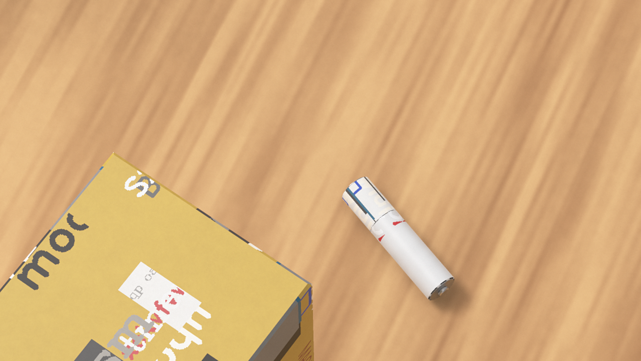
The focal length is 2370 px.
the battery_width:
1 cm.
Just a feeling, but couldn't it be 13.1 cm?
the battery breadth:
1 cm.
